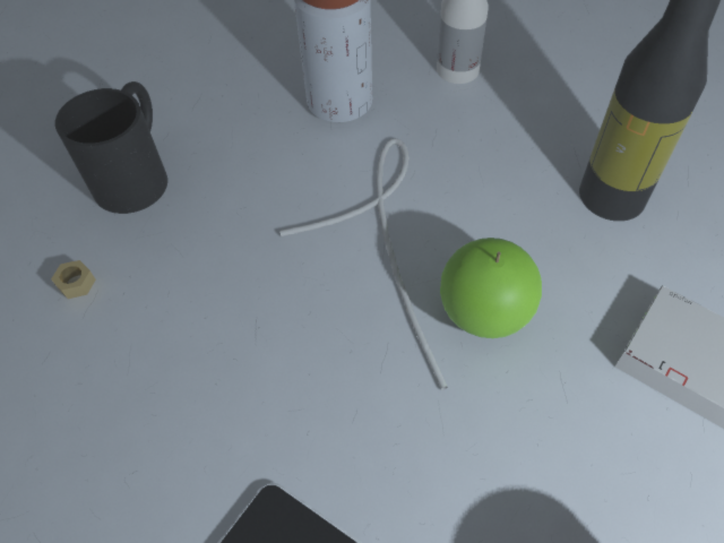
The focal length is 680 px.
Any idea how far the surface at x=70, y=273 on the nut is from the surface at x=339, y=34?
0.293 m

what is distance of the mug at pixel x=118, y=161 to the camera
0.55 m

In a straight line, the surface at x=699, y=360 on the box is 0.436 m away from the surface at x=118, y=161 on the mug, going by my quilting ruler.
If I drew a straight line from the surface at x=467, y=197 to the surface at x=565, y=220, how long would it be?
0.081 m

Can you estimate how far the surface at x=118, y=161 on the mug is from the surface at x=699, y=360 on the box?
0.436 m

